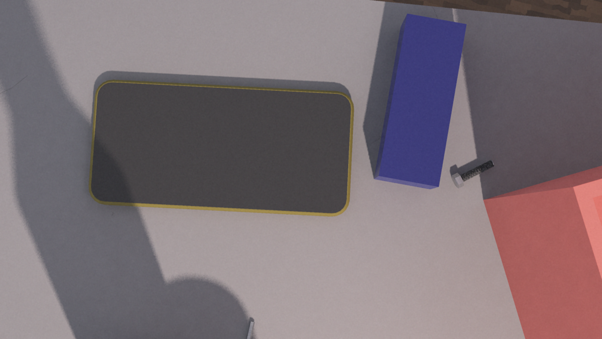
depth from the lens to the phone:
505mm
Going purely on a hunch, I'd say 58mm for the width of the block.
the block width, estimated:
38mm
